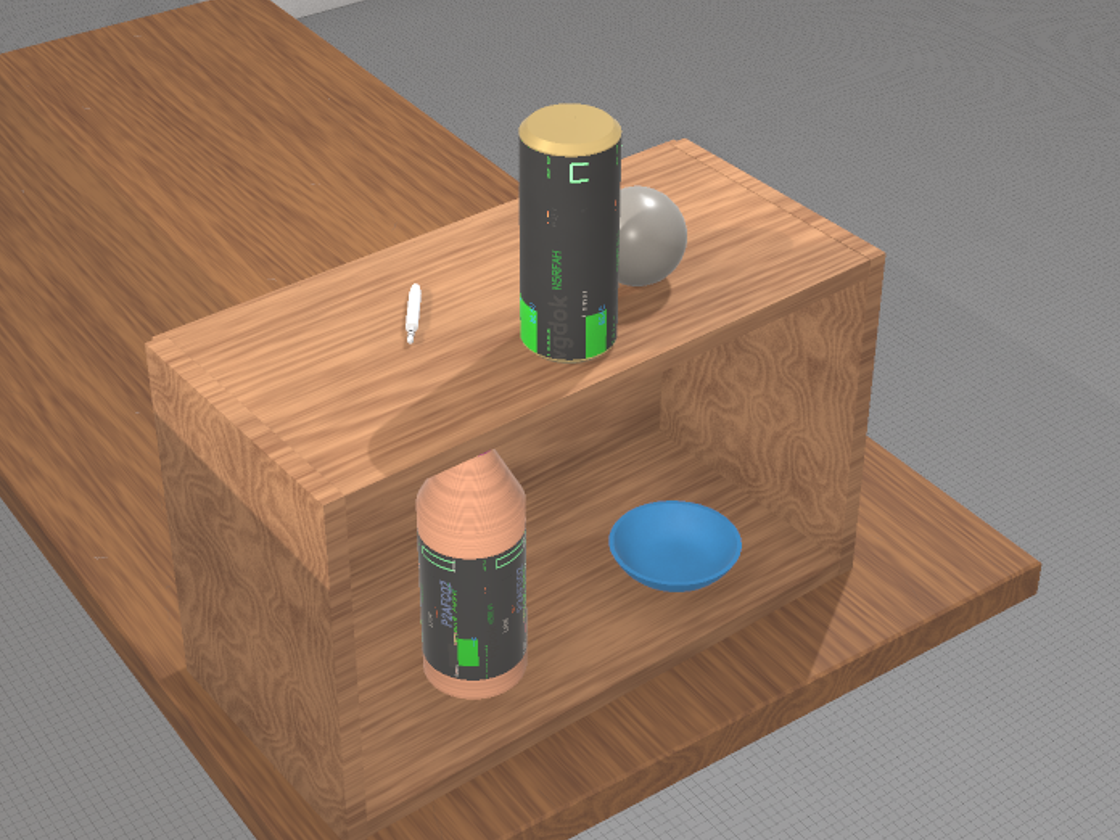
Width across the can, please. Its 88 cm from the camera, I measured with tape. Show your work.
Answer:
Depth ≈ 88.0 cm (from the question)
Edges: (520, 233), (618, 233)
Apparent span = 618 - 520 = 98 px
Focal length ≈ 2050 px
Actual span = depth * apparent span / focal length = 88.0 * 98 / 2050 = 4.2 cm
